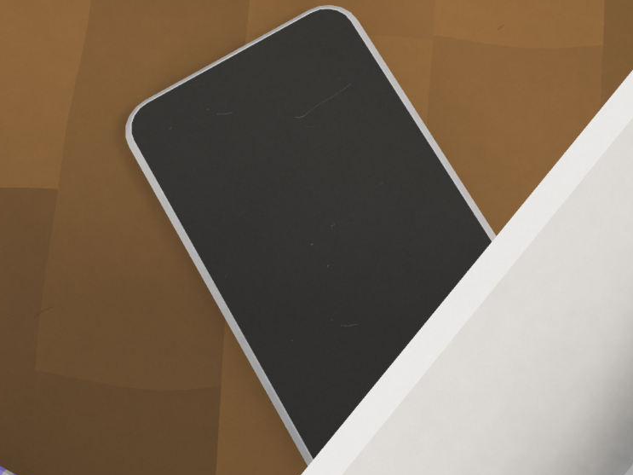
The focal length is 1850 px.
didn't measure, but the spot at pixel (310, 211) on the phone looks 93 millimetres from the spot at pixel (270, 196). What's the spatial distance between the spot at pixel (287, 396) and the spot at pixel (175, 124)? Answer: The distance is about 83 millimetres.
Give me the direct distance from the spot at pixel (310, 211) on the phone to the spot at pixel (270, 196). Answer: It's about 12 millimetres.
